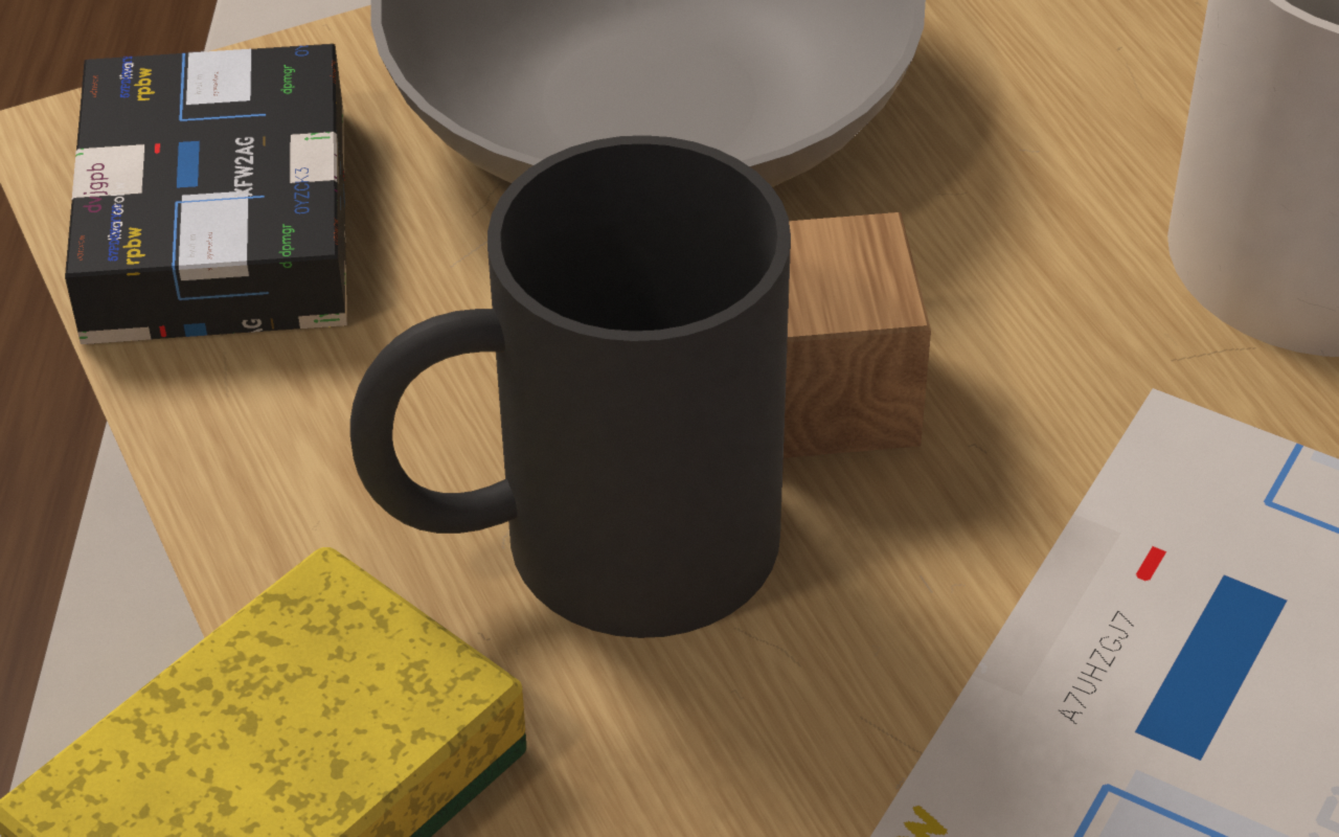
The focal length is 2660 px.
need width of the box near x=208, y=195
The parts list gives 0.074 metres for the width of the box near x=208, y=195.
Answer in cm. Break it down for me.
Physical size: about 7.4 cm, as given
Answer: 7.4 cm
